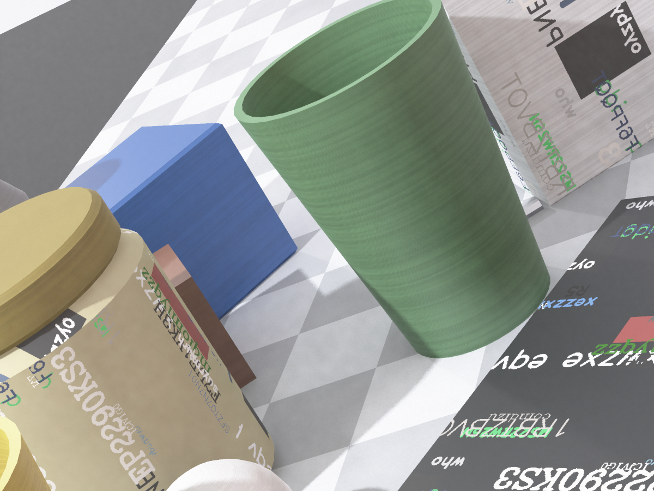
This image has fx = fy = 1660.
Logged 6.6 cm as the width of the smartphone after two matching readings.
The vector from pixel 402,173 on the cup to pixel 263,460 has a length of 9.8 cm.
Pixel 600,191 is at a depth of 57.2 cm.
